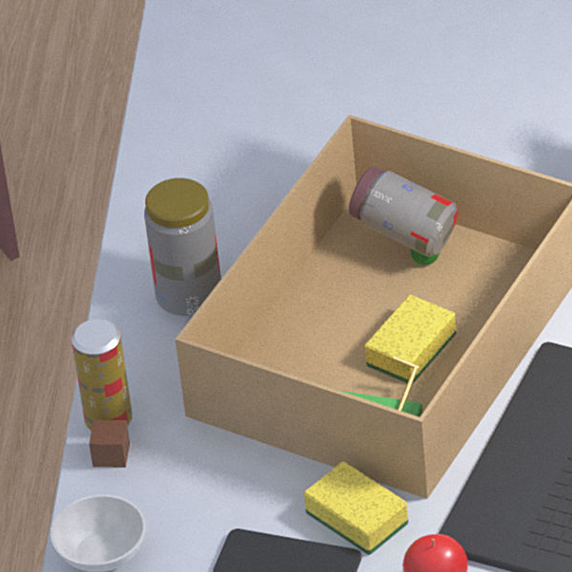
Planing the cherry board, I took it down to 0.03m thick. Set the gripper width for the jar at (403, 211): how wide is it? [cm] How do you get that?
Distance ~ 443.8 cm
Opposite edges: (389, 237), (416, 184)
Size in the image = sqrt((416 - 389)**2 + (237 - 184)**2) = 59 px
Focal length ~ 3940 px
Physical size = distance * size in the image / focal length = 443.8 * 59 / 3940 = 6.6 cm
